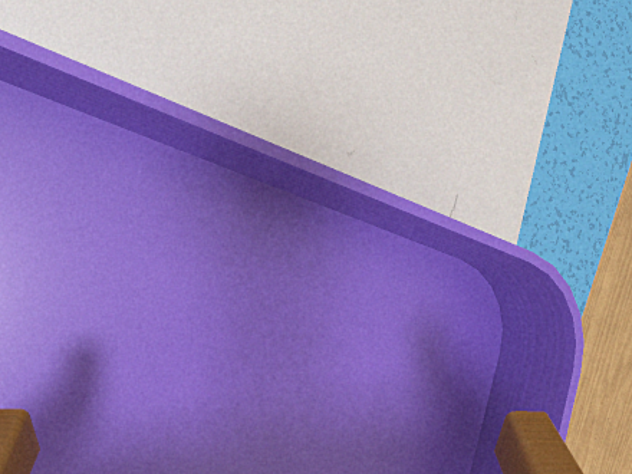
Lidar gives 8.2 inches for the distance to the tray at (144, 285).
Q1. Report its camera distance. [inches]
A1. 8.2

